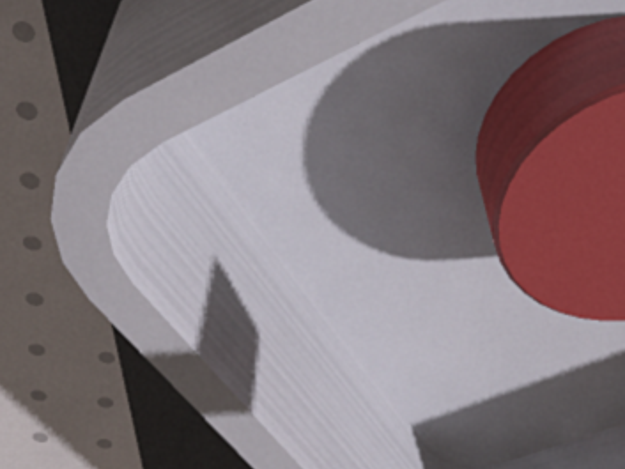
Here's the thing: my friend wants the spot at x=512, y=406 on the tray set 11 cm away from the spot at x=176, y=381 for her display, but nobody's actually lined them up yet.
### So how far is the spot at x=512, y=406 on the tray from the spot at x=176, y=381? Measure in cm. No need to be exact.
10 cm

